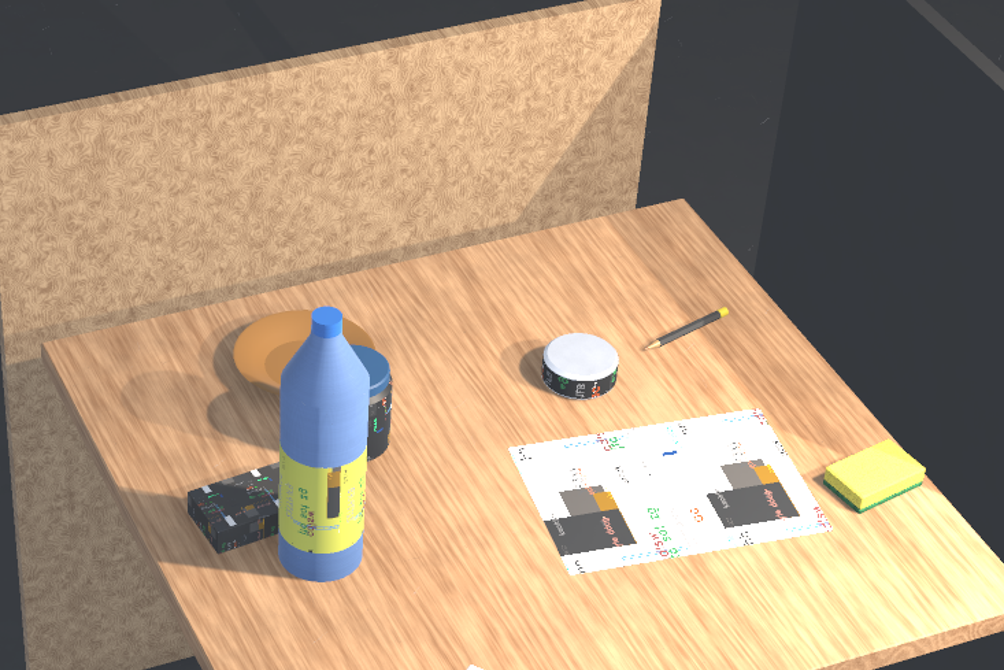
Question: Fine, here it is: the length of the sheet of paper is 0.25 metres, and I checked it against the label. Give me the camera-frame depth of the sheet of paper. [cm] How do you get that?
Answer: Physical size = 25.0 cm (given)
Opposite edges: (538, 511), (795, 469)
Apparent size = √((795 - 538)² + (511 - 469)²) = 260 px
Focal length ≈ 2560 px
Depth = focal length · physical size / apparent size = 2560 · 25.0 / 260 = 246.2 cm
